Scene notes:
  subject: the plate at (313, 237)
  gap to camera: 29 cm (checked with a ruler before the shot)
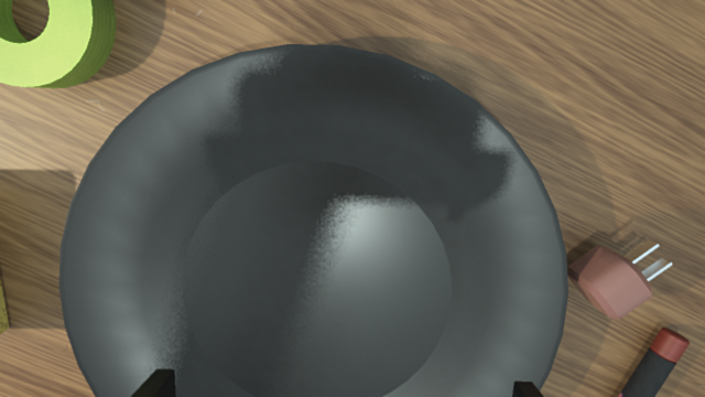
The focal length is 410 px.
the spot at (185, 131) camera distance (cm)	26
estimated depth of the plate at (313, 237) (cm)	29
